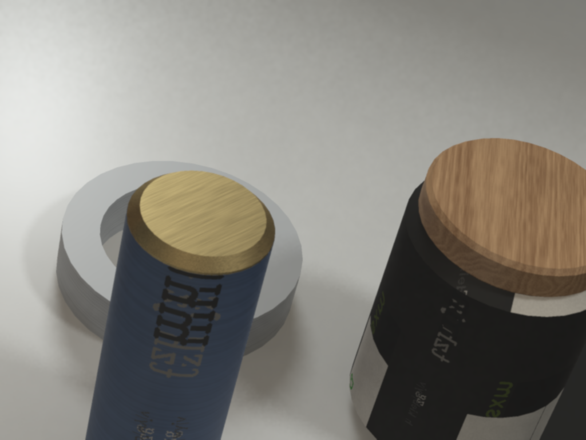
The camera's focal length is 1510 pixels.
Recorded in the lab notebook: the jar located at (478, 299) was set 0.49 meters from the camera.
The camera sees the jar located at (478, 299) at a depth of 0.49 meters.
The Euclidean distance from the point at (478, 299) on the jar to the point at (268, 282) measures 0.11 meters.
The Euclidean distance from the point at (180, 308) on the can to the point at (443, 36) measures 0.36 meters.
